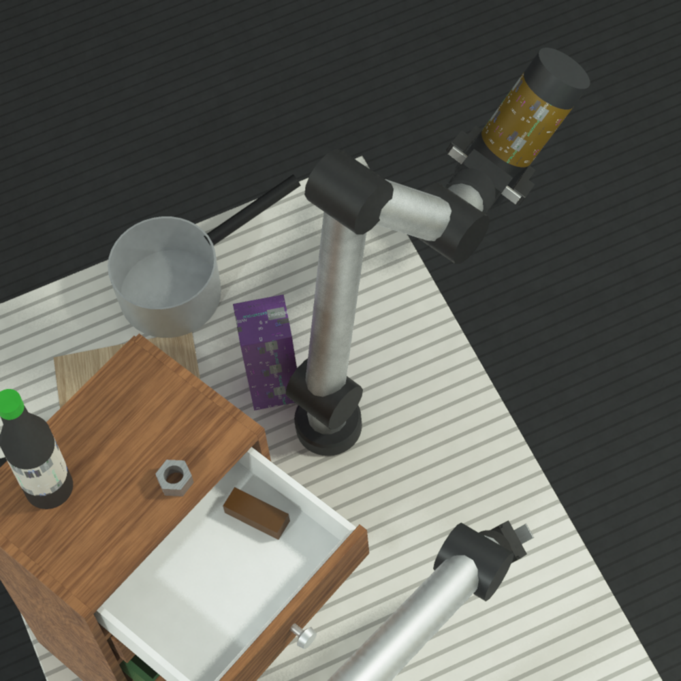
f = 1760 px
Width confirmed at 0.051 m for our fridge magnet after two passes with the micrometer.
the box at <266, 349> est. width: 0.08 m
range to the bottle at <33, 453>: 2.01 m
